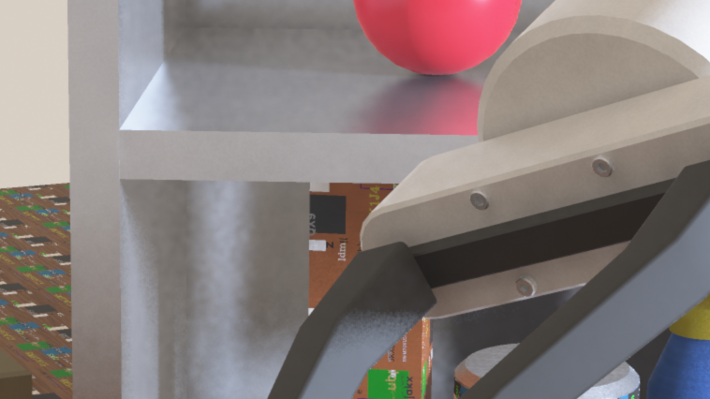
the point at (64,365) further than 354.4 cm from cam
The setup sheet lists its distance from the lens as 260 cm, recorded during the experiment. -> no
